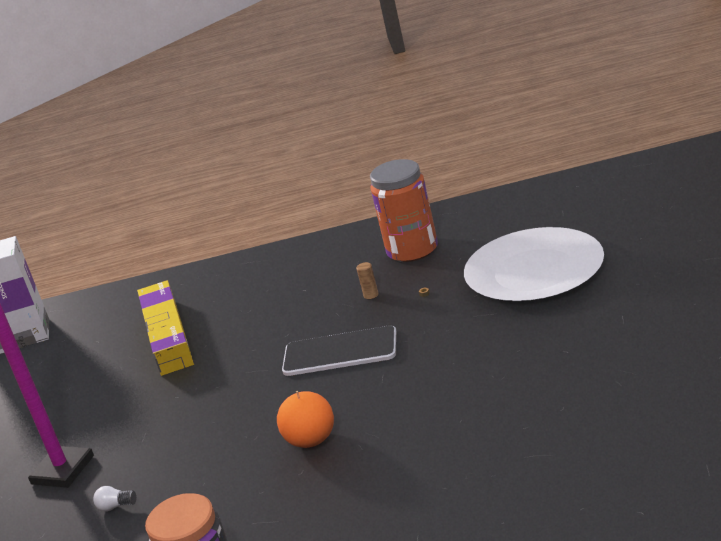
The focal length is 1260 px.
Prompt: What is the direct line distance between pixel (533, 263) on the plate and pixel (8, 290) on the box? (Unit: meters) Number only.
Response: 0.76

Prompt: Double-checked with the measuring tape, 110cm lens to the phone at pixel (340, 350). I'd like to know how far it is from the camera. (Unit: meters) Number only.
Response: 1.1

